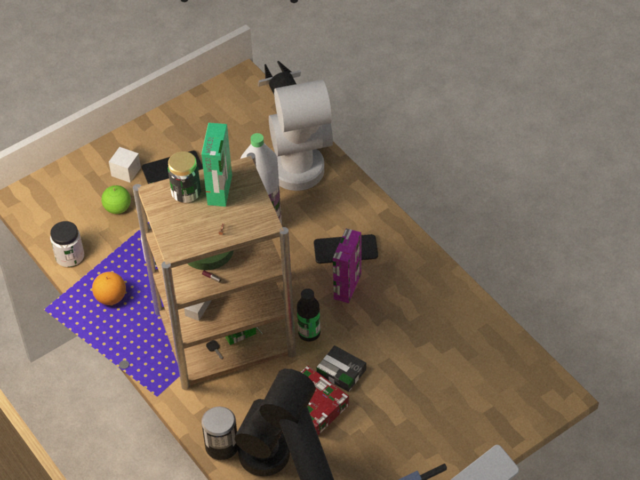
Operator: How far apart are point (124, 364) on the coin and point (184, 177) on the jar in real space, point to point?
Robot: Between point (124, 364) on the coin and point (184, 177) on the jar, the distance is 0.57 meters.
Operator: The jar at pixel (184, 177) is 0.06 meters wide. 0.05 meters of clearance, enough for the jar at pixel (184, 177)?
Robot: nope
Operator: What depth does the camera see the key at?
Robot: The depth of the key is 3.49 meters.
